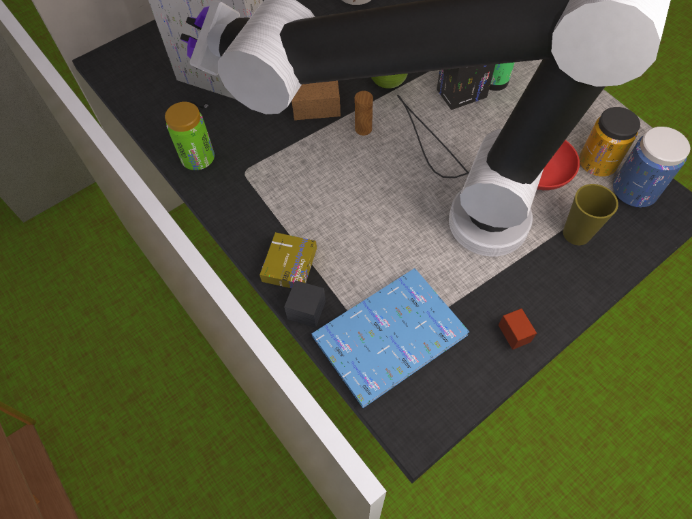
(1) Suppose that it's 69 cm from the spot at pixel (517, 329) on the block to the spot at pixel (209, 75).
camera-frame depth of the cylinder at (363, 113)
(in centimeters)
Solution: 99.2 cm.
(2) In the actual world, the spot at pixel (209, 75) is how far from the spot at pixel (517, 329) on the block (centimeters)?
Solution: 69 cm.
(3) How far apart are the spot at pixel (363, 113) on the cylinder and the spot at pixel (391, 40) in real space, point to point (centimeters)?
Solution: 35.8 cm.
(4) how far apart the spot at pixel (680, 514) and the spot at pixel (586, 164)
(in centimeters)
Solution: 80.1 cm.
